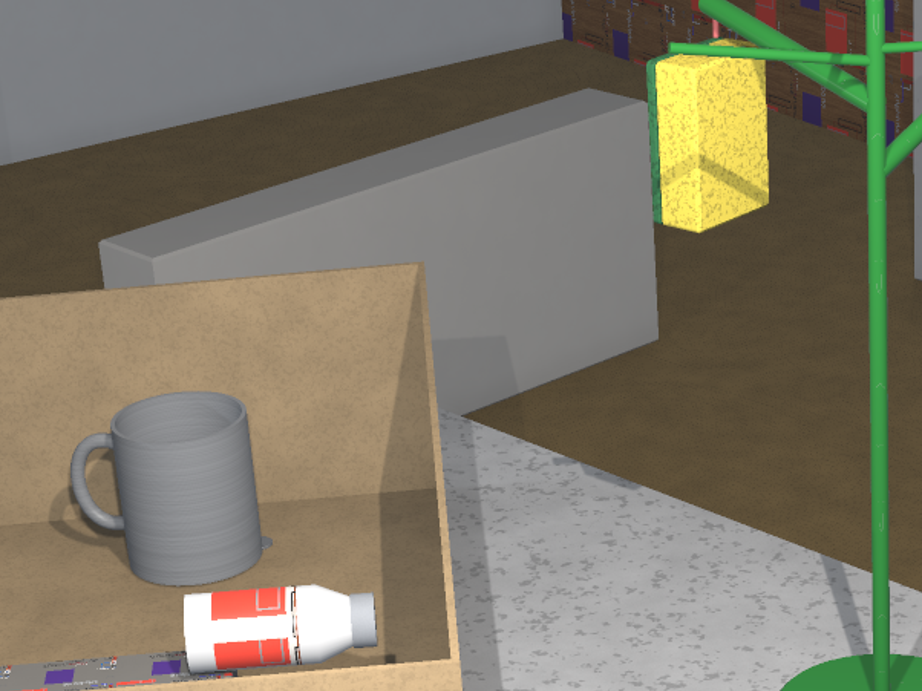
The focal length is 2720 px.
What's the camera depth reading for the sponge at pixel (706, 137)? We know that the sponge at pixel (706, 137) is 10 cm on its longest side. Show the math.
Actual size = 10.0 cm (your figure)
Opposite edges: (705, 57), (710, 229)
Apparent size = √((710 − 705)² + (229 − 57)²) = 172 px
Depth = focal length × actual size / apparent size = 2720 × 10.0 / 172 = 158.1 cm
